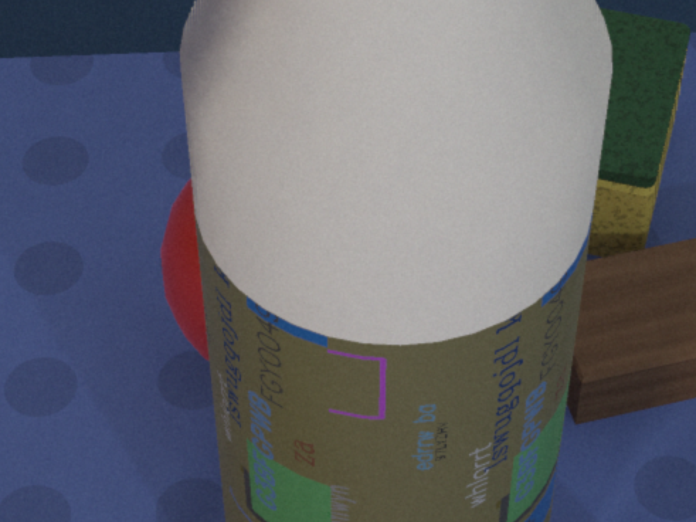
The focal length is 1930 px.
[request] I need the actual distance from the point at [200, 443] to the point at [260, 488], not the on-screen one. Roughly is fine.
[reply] Roughly 0.11 m
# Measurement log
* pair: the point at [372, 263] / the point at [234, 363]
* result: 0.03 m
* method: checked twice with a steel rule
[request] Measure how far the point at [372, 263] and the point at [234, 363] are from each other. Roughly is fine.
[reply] 0.03 m
